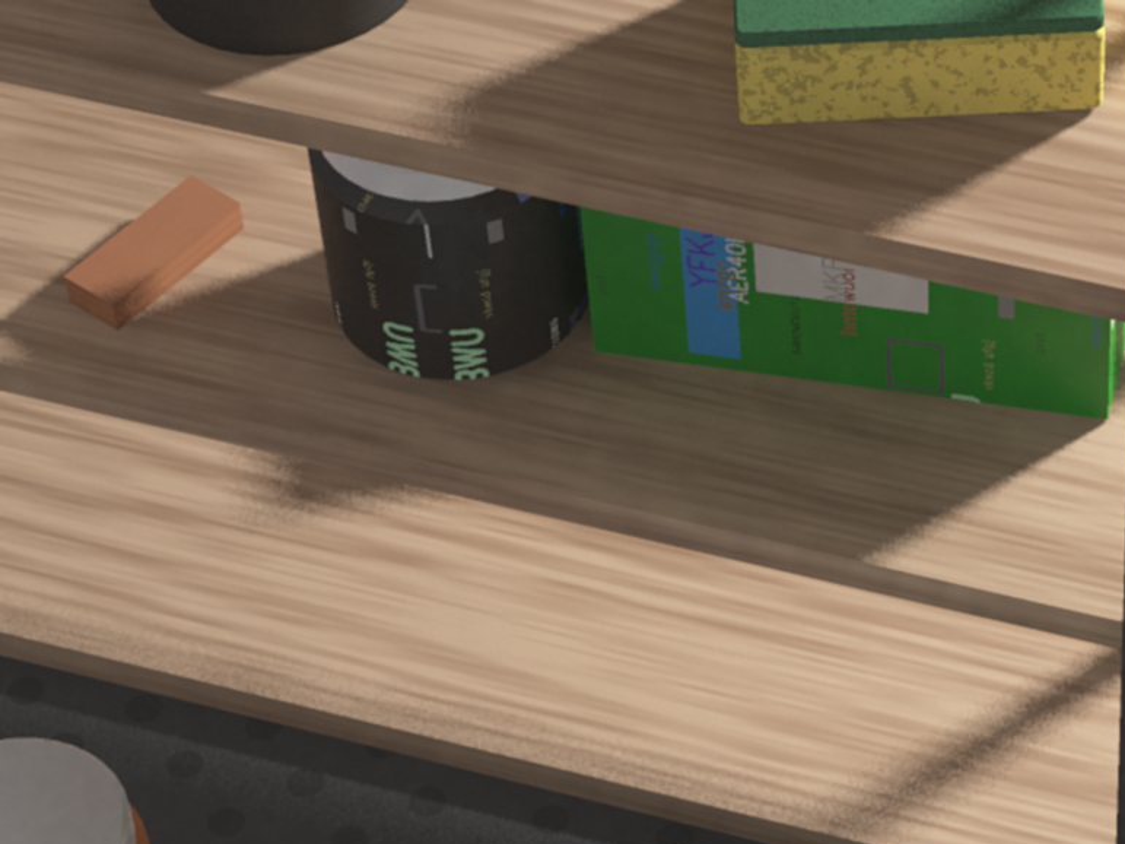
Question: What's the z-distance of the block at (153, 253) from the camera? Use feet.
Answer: About 4.8 feet.

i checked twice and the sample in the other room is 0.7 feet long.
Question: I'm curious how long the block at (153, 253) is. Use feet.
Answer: About 0.2 feet.

